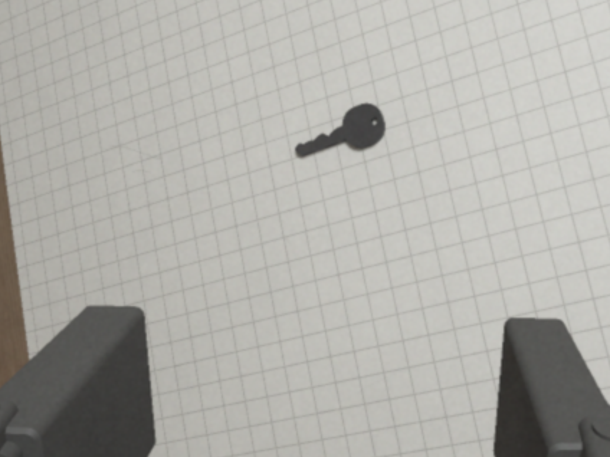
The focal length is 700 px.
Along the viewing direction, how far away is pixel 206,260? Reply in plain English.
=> The z-distance from the camera to pixel 206,260 is 43cm.
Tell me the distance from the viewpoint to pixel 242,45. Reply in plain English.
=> The camera is separated from pixel 242,45 by 43cm.
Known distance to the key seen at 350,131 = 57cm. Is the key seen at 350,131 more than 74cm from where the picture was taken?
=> No.
